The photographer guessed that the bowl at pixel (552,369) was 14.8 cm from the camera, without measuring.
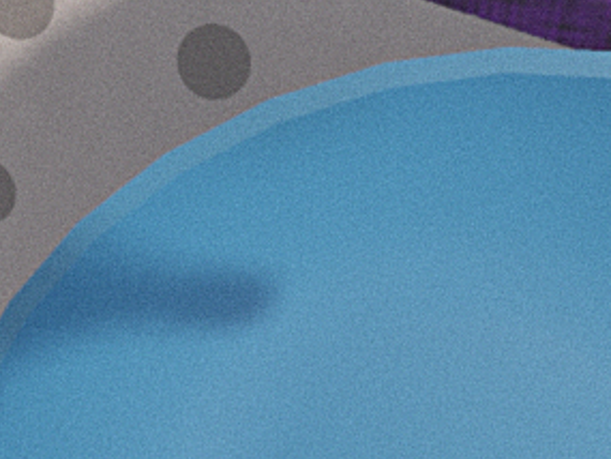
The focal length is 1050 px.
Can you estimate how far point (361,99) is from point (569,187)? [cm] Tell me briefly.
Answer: Straight-line distance, point (569,187) to point (361,99): 4.4 cm.
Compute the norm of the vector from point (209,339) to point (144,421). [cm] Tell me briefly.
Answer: A string stretched from point (209,339) to point (144,421) would measure 1.8 cm.
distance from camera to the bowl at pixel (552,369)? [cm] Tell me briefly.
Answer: Relative to the camera, the bowl at pixel (552,369) sits at a depth of 17.7 cm.
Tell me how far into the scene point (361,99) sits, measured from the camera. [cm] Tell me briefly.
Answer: Point (361,99) has a depth from the camera of 13 cm.
